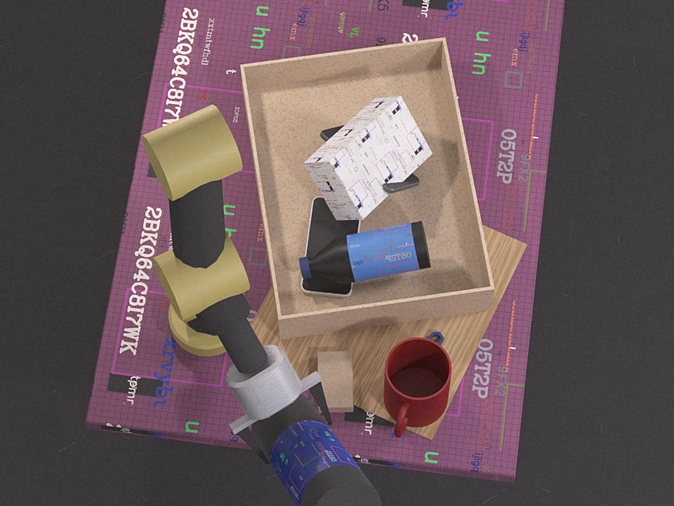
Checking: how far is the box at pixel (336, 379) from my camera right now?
2.93 meters.
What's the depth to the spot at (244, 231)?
3.04 meters.
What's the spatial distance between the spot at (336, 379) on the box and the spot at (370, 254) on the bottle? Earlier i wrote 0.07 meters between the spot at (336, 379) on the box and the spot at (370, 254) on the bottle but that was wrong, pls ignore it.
0.18 meters.
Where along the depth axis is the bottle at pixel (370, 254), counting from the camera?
2.94 meters.
